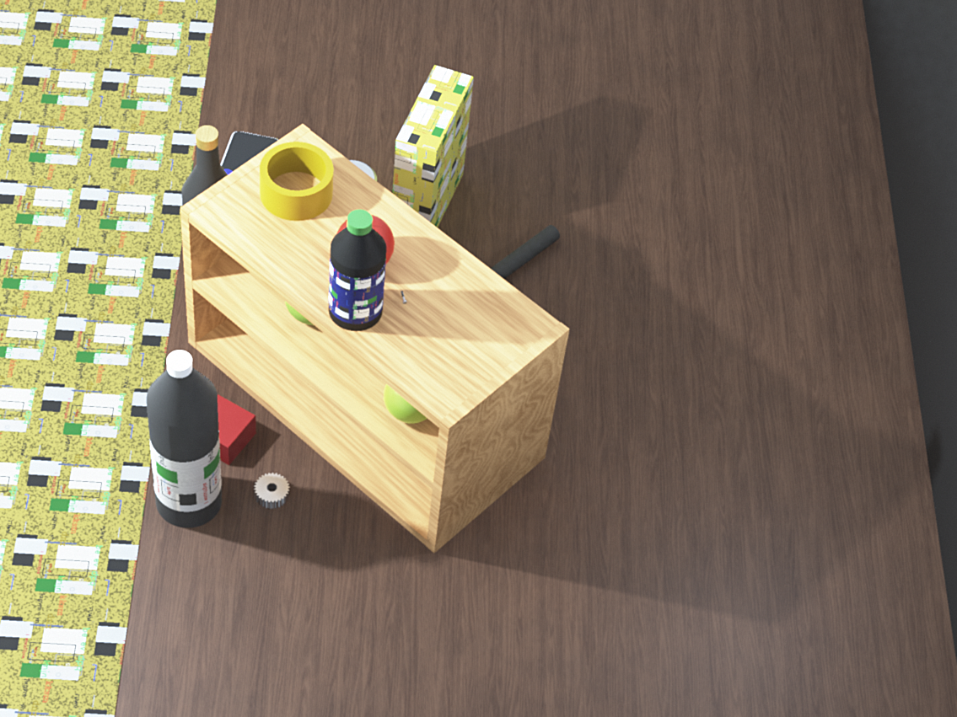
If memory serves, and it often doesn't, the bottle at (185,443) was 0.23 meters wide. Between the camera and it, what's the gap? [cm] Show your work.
True span ≈ 8.5 cm
Opposite edges: (150, 441), (218, 437)
Span in the image = √((218 − 150)² + (441 − 437)²) = 68 px
Focal length ≈ 1980 px
Distance = focal length × true span ÷ span in the image = 1980 × 8.5 ÷ 68 = 247.5 cm
